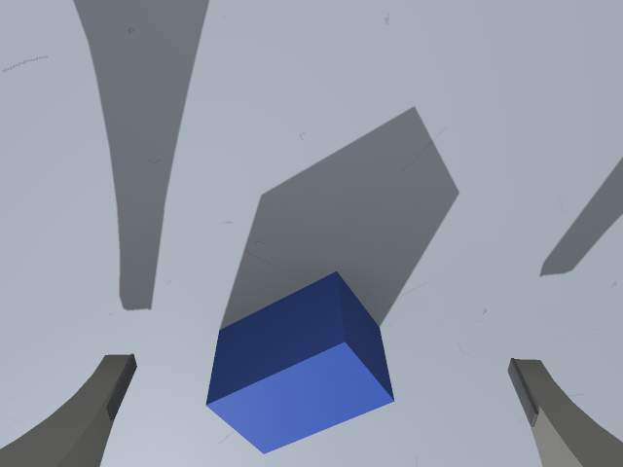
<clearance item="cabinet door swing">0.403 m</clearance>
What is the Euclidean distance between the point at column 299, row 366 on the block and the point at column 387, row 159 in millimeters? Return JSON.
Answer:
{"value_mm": 49}
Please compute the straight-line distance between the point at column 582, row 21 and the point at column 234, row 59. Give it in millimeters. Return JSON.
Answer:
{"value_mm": 66}
